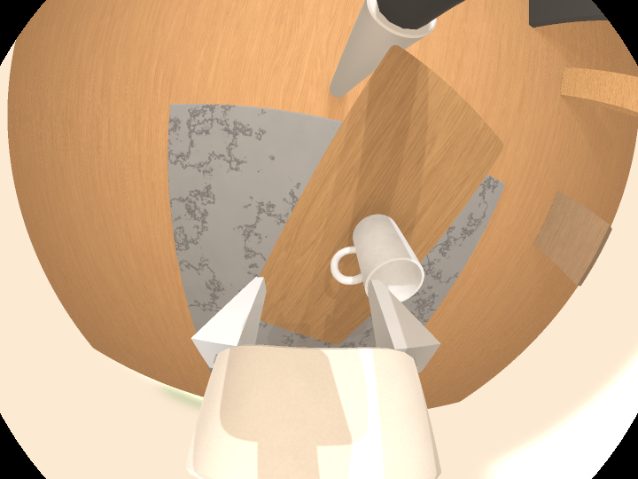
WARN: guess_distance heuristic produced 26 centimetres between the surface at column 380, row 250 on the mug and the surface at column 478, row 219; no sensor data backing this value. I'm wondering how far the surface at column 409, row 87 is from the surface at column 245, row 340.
approx. 30.5 centimetres
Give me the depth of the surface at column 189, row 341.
approx. 211.4 centimetres
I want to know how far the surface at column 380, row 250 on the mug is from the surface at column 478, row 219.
approx. 22.1 centimetres
